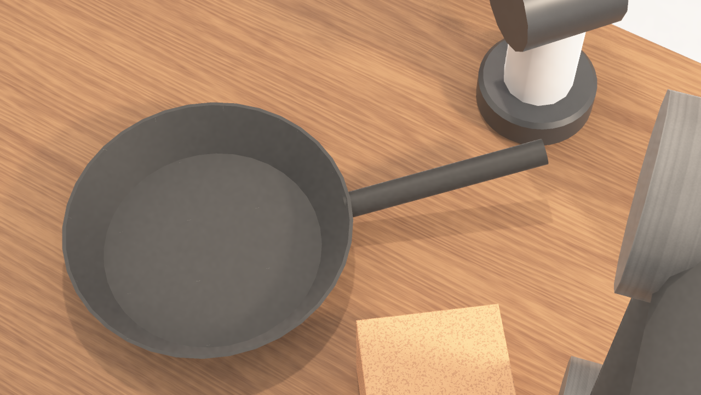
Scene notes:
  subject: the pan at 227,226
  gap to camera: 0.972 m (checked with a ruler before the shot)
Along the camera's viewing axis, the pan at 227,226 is 0.972 m out.
